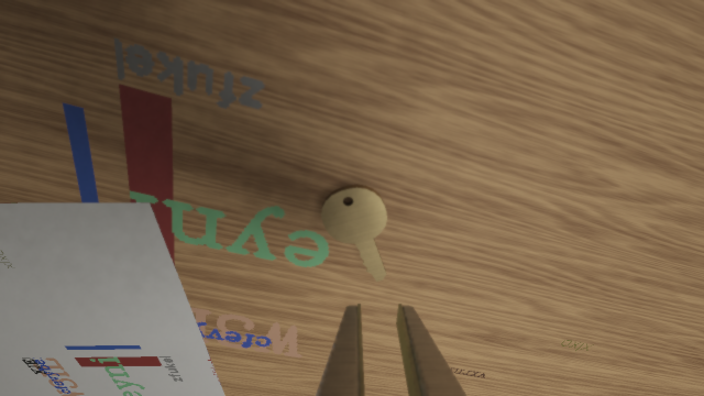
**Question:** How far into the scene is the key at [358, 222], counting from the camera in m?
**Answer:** 0.11 m

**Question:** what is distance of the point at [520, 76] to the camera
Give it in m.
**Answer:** 0.089 m

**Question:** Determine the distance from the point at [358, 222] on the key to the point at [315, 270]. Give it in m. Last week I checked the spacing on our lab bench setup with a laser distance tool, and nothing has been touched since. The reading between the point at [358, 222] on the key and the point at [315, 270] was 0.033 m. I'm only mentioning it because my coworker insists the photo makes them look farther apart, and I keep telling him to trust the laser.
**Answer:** 0.033 m

